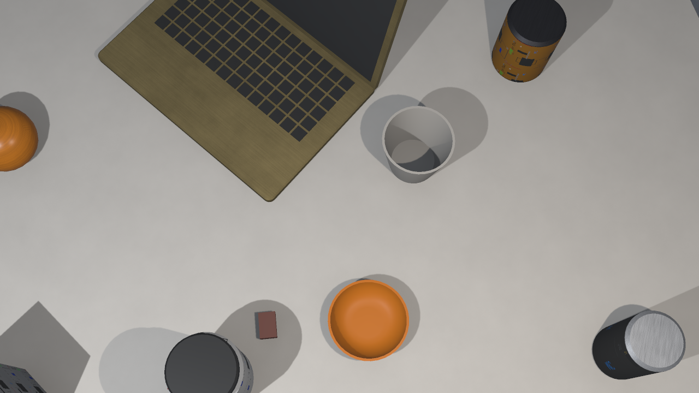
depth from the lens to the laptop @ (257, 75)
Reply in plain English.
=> The distance between the lens and the laptop @ (257, 75) is 106.1 centimetres.
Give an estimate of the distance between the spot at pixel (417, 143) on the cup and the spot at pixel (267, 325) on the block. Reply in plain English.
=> Between the spot at pixel (417, 143) on the cup and the spot at pixel (267, 325) on the block, the distance is 30.5 centimetres.
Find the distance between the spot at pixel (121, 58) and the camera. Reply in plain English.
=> The z-distance from the camera to the spot at pixel (121, 58) is 106.6 centimetres.
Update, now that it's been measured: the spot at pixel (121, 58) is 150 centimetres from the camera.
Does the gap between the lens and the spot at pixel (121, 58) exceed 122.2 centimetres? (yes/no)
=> yes
